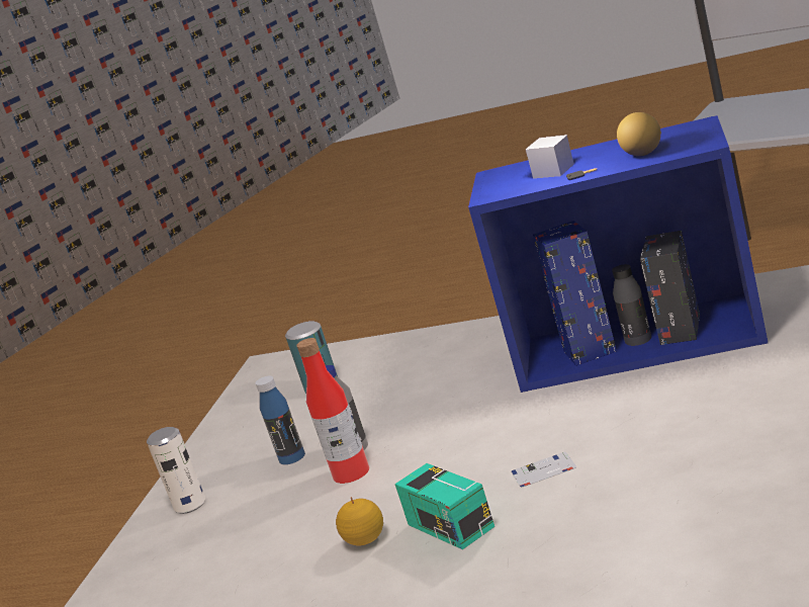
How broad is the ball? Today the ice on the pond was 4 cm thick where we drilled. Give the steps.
Distance from the camera ≈ 194.4 cm
Opposite edges: (623, 149), (654, 118)
Size in pixels = √((654 - 623)² + (149 - 118)²) = 44 px
Focal length ≈ 1280 px
Actual size = distance from the camera × size in pixels / focal length = 194.4 × 44 / 1280 = 6.7 cm
